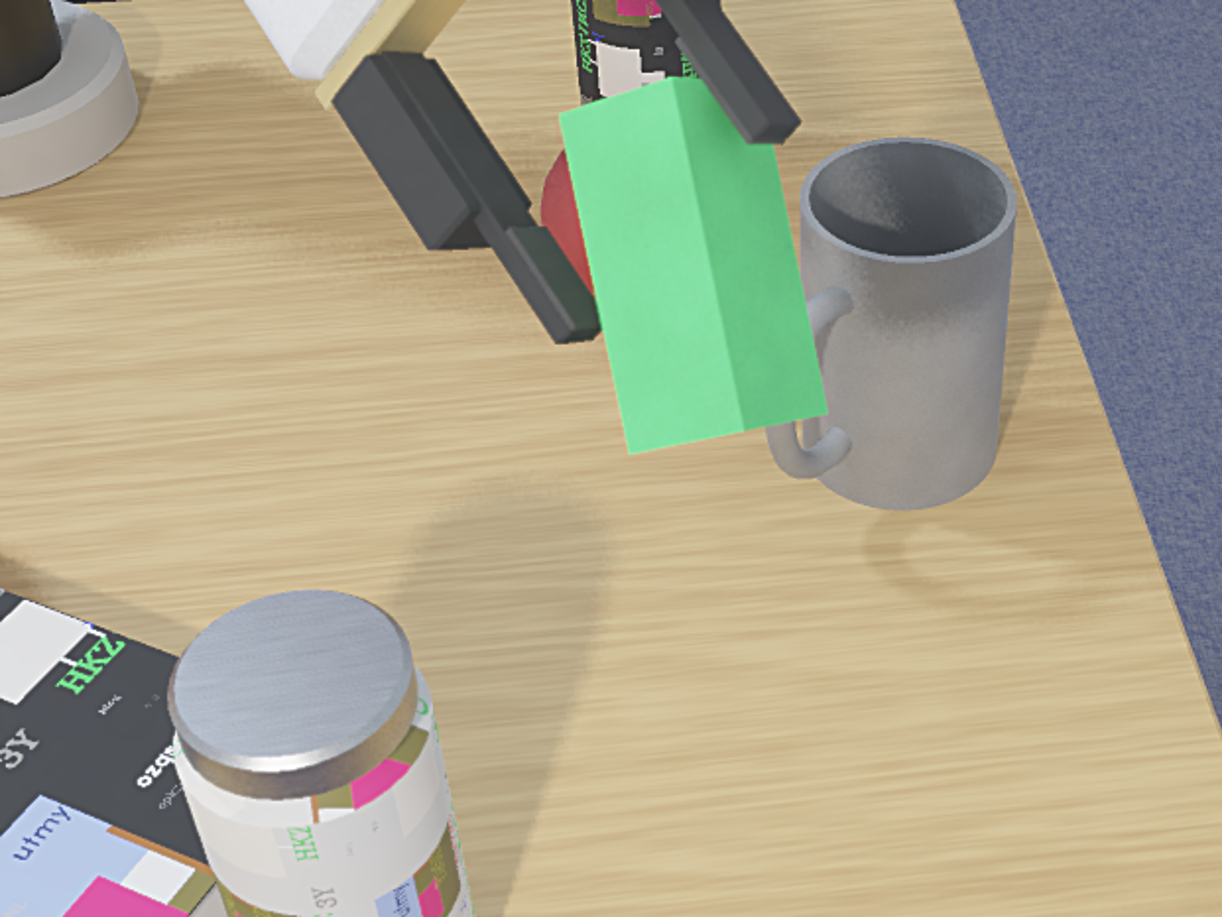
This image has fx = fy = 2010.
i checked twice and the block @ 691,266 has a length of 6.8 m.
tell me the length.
It looks closer to 6.8 centimeters, so I'd double-check that 6.8 m.
